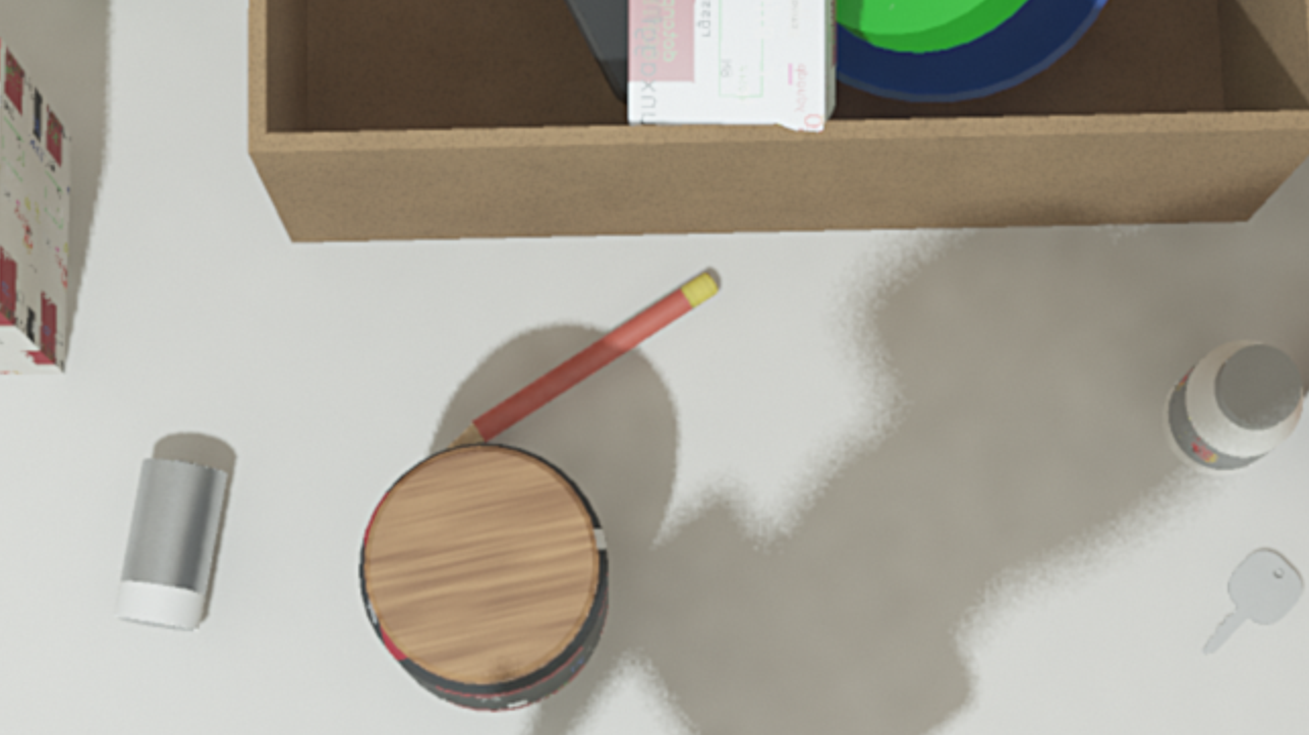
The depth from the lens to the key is 1316 mm.
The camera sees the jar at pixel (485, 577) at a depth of 1188 mm.
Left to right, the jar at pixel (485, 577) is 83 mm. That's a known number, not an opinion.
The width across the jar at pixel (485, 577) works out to 83 mm.
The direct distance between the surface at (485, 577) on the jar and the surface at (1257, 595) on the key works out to 308 mm.
